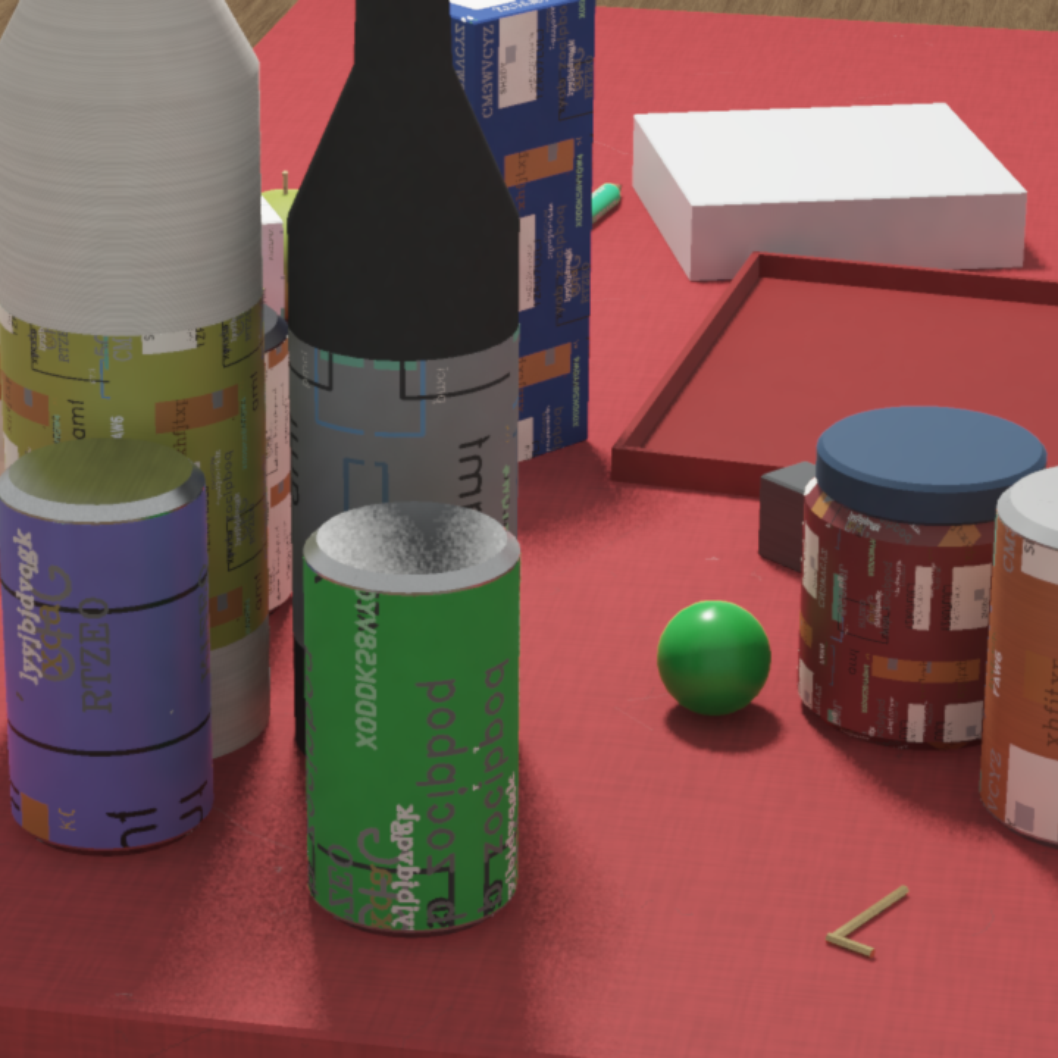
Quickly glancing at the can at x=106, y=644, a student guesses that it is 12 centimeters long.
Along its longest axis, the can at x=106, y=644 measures 13 centimeters.
